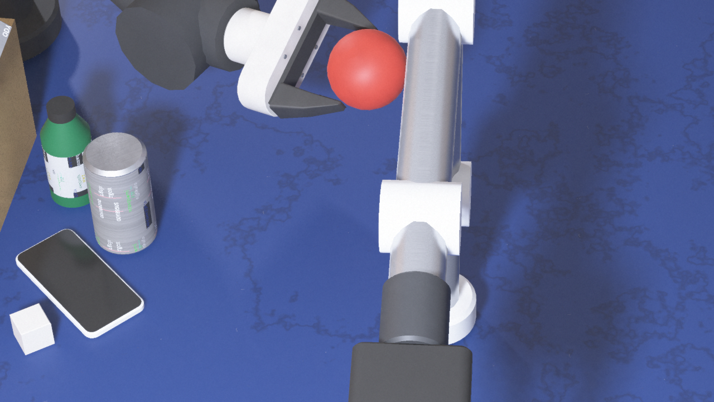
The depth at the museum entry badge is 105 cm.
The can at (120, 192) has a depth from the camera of 215 cm.
